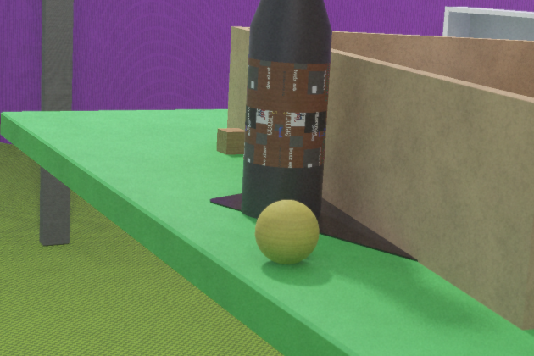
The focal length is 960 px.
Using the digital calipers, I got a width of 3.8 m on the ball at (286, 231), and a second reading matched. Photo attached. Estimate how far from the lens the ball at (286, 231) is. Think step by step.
3.8 m can't be right, so I'll go by the picture.
Actual size ~ 3.8 cm
Opposite edges: (264, 209), (309, 254)
Apparent size = sqrt((309 - 264)**2 + (254 - 209)**2) = 64 px
Depth = focal length * actual size / apparent size = 960 * 3.8 / 64 = 57.0 cm
